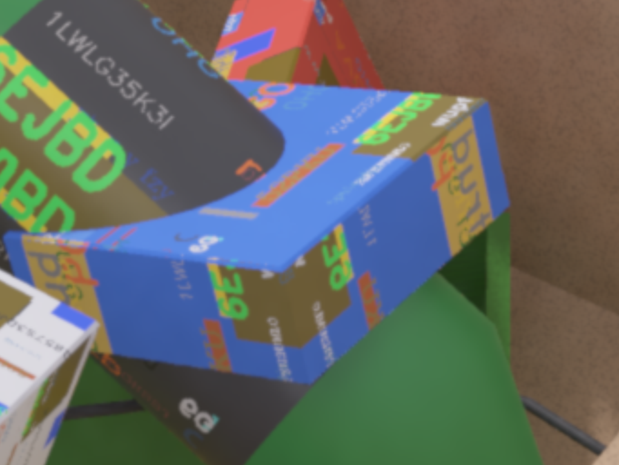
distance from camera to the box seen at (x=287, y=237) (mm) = 551
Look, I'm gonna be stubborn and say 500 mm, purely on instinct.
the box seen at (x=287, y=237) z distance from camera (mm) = 551
